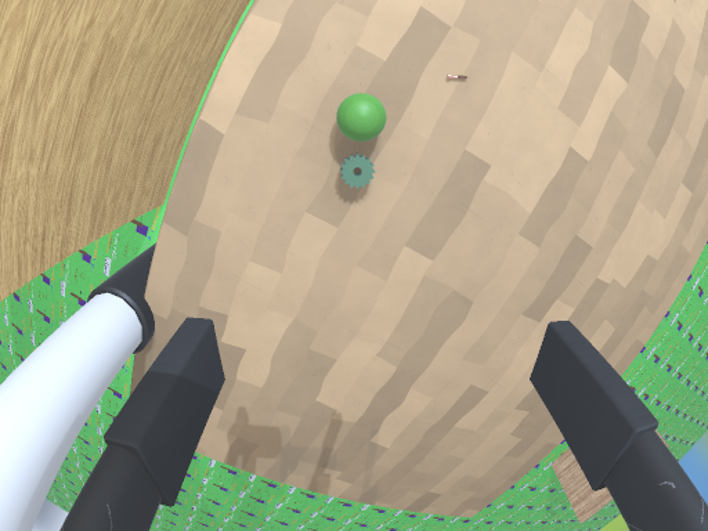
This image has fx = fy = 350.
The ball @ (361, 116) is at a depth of 244 mm.
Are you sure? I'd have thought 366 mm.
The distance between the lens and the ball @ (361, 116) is 244 mm.
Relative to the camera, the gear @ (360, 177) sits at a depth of 282 mm.
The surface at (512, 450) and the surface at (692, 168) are 487 mm apart.
